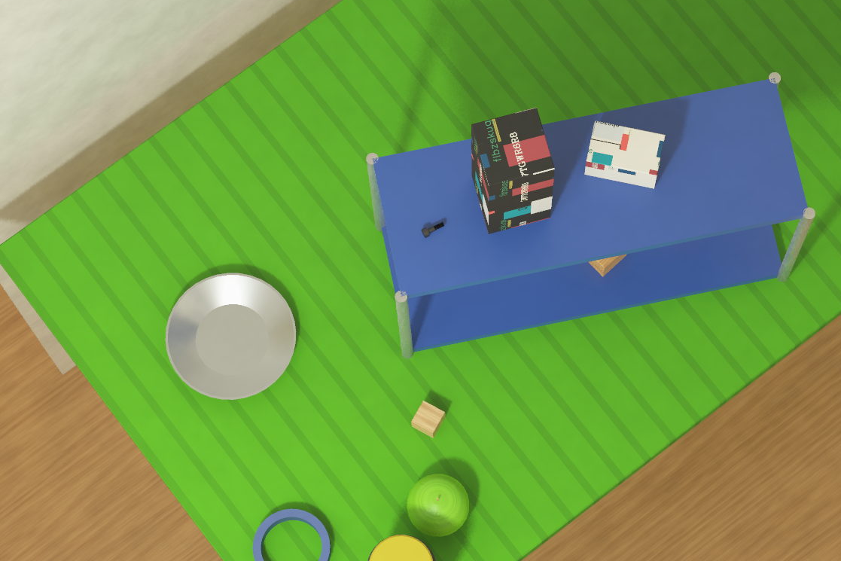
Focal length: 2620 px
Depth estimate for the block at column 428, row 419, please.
10.8 feet
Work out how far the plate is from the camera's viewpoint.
11 feet
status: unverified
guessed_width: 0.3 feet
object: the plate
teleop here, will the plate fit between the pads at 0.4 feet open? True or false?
False
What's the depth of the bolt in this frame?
10.1 feet
